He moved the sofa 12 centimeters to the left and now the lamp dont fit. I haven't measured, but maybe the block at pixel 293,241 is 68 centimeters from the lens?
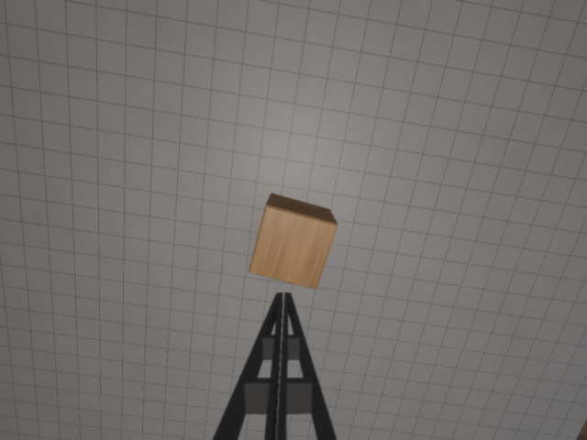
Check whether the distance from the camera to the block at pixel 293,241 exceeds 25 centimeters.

nope

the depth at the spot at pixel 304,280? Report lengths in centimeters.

19 centimeters

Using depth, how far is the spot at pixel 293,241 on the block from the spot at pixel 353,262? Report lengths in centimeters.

7 centimeters

